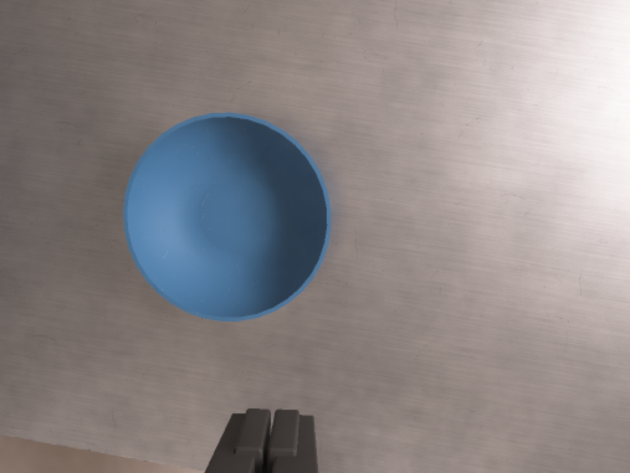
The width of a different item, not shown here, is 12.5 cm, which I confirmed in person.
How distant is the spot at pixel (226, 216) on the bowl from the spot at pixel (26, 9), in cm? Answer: 21.8
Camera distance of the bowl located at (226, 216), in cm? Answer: 42.1
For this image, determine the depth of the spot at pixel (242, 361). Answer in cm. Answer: 44
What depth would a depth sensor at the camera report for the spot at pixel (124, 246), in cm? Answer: 43.3
